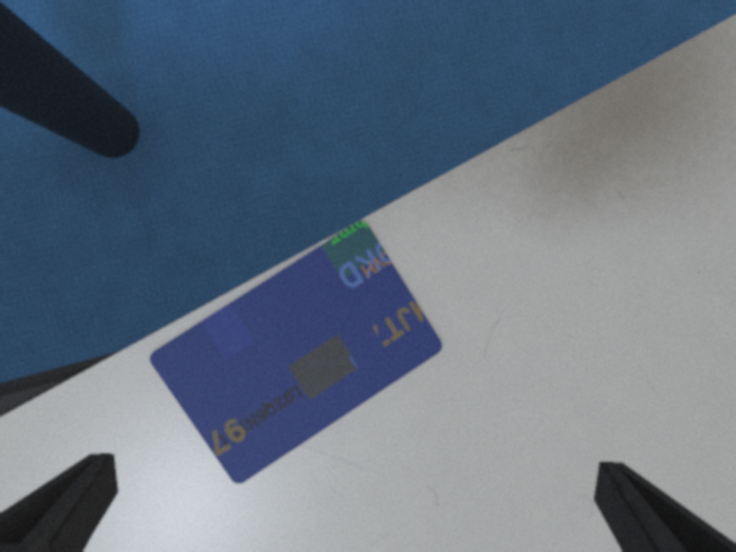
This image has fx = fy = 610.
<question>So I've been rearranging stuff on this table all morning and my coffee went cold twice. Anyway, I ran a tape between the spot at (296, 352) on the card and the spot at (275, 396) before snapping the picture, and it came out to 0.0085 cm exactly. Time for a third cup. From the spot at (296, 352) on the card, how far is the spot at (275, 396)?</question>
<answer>Roughly 1.6 cm. The 0.0085 cm figure must have the wrong number or unit.</answer>
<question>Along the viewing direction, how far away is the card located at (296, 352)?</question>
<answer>That's 20.6 cm.</answer>
